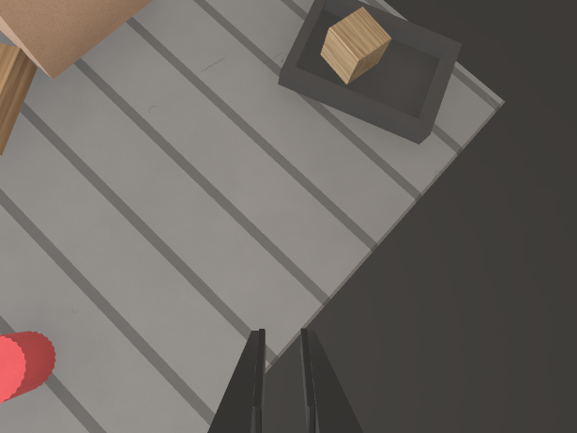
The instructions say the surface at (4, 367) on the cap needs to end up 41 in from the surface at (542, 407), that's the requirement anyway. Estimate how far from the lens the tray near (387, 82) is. 9.9 in
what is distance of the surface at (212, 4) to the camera 9.9 in
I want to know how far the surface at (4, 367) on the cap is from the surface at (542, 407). 48.1 in
